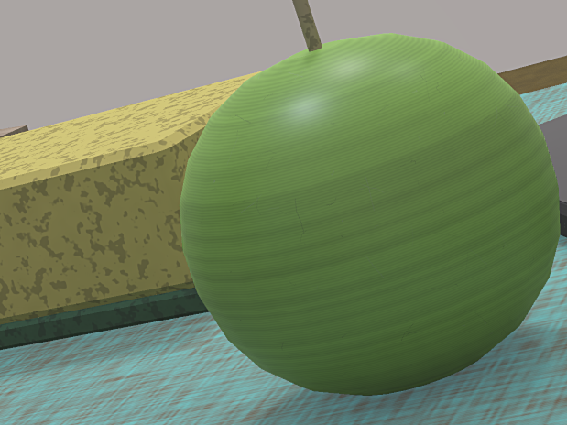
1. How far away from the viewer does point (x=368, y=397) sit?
approximately 349 mm
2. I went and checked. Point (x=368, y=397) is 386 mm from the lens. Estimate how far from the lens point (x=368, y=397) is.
386 mm
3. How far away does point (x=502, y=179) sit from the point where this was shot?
approximately 356 mm
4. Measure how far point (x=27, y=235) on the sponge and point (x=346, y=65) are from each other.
approximately 171 mm
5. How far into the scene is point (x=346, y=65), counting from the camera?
approximately 362 mm
